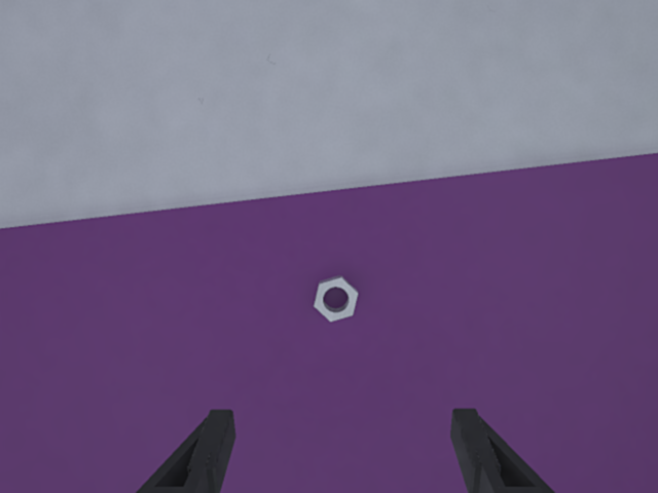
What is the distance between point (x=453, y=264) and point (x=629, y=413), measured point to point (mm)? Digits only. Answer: 101
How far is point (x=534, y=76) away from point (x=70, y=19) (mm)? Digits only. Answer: 192
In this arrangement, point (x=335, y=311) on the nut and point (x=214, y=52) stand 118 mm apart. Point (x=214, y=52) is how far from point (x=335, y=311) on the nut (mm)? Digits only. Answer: 118
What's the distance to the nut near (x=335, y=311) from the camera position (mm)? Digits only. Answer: 191
